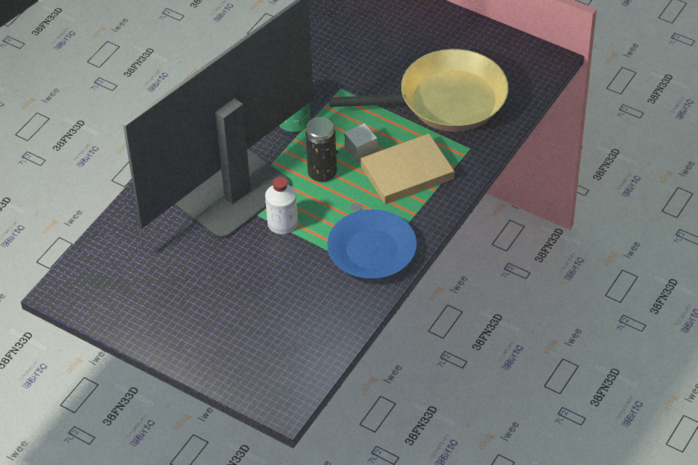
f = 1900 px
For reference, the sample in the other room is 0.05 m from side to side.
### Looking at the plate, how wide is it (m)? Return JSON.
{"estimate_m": 0.19}

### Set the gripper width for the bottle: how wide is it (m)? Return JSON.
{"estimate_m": 0.06}

